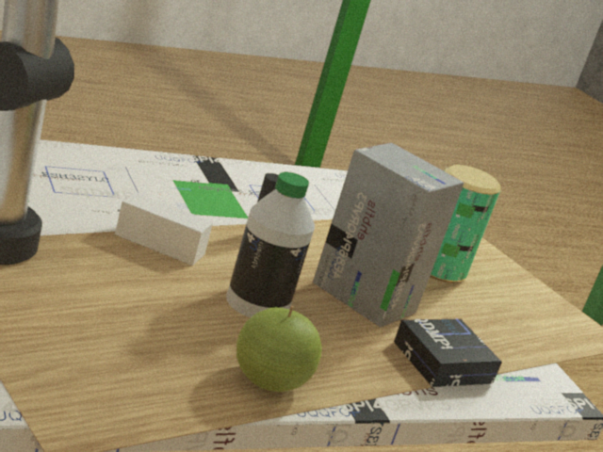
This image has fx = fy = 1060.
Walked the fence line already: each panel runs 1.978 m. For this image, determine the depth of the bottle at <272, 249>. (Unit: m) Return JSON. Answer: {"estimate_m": 0.986}
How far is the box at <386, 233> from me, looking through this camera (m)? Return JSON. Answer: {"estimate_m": 1.044}
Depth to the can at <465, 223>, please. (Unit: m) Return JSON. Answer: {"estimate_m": 1.17}
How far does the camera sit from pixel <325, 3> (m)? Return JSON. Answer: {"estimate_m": 4.006}
